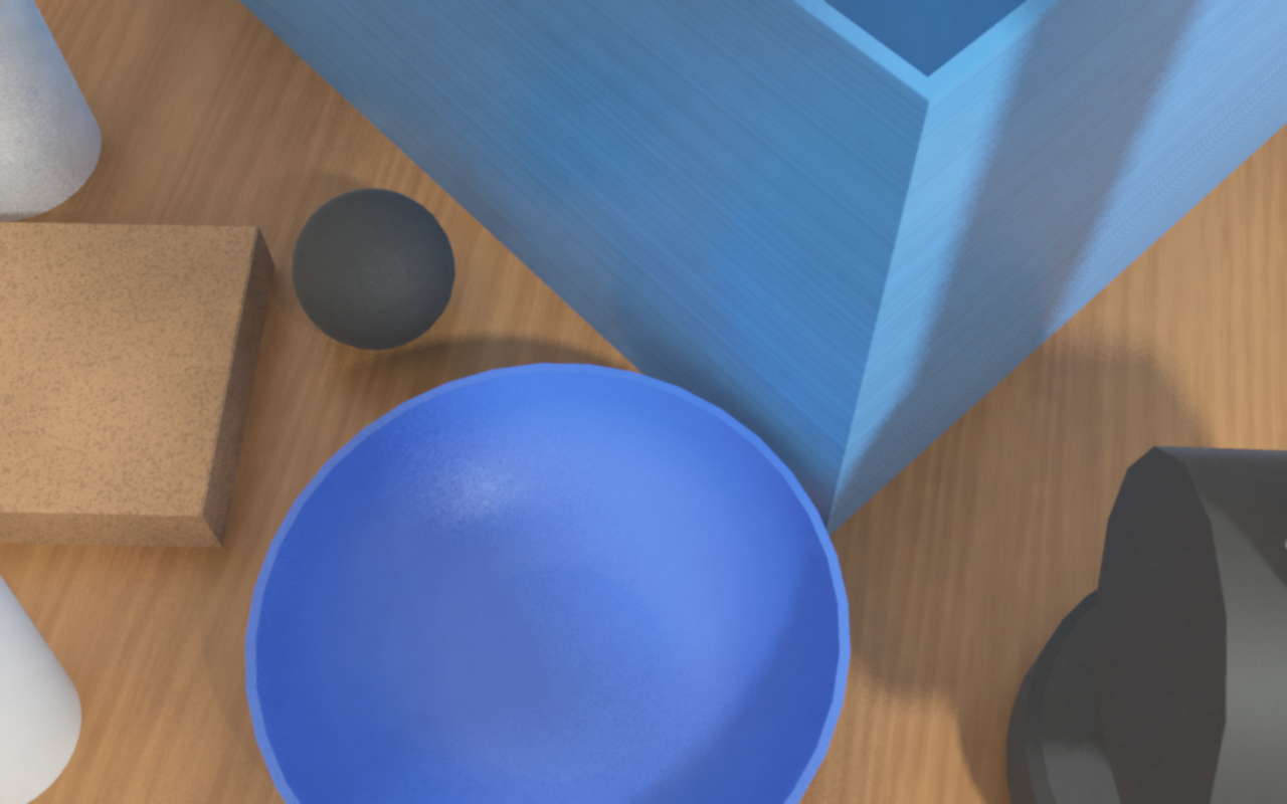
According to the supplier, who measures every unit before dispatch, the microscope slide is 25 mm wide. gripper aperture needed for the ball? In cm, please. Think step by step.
Distance from the camera ≈ 49.4 cm
Edge pixels: (300, 232), (445, 305)
Size in the image = sqrt((445 - 300)^2 + (305 - 232)^2) = 162 px
Focal length ≈ 1440 px
True size = distance from the camera * size in the image / focal length = 49.4 * 162 / 1440 = 5.6 cm
